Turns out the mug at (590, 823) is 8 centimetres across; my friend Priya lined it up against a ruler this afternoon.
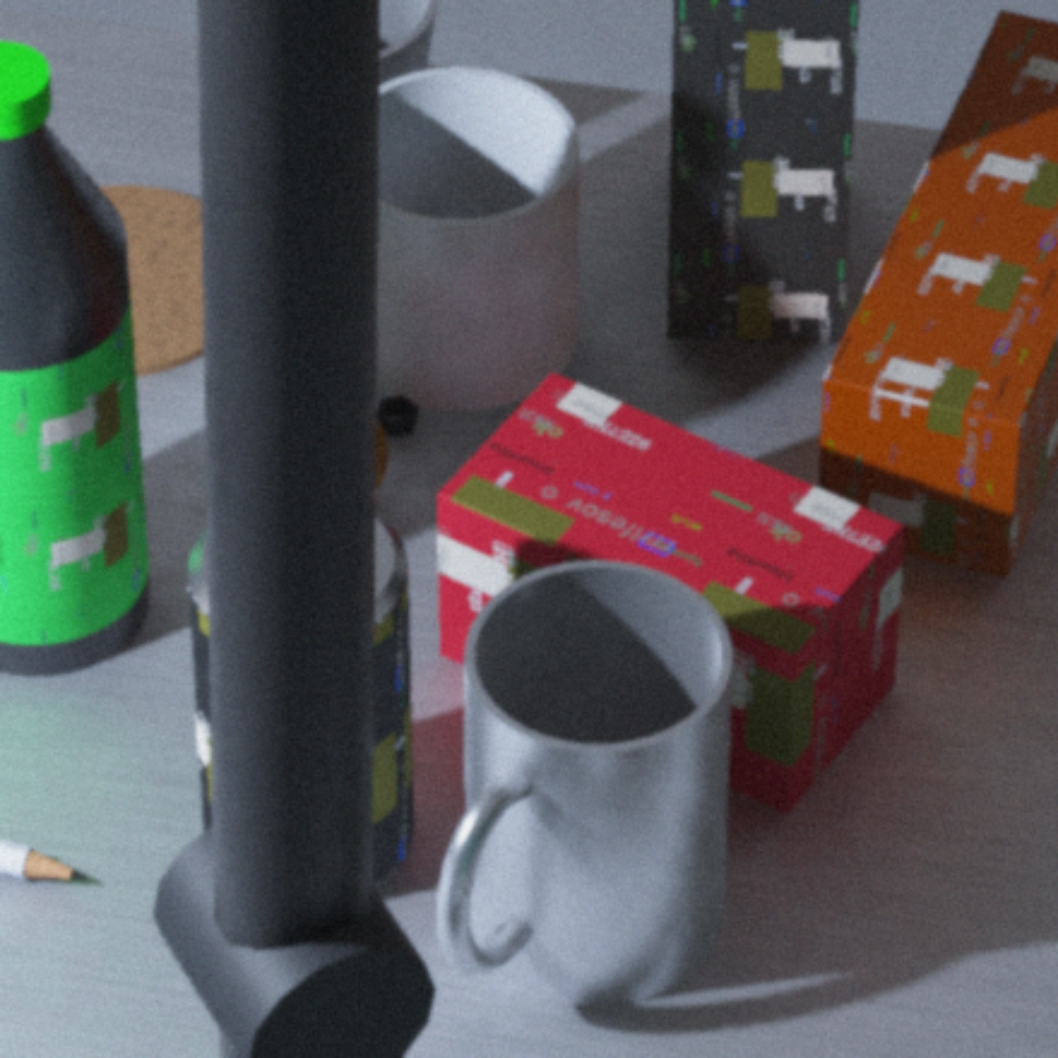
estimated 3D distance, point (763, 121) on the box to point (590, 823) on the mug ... 31 centimetres
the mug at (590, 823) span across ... 8 centimetres
